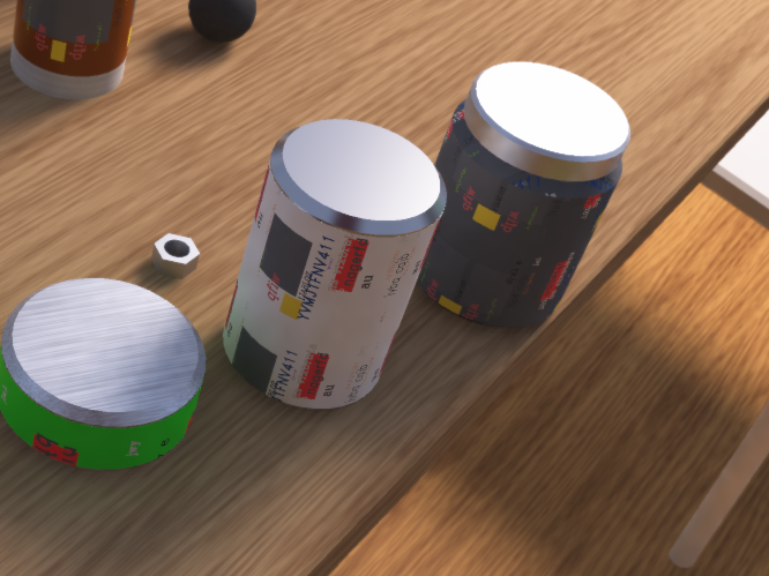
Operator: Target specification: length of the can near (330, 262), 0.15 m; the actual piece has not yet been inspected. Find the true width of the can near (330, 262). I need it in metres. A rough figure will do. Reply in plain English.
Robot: Something like 0.07 m.
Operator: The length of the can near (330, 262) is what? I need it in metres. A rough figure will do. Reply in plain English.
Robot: It measures roughly 0.13 m.
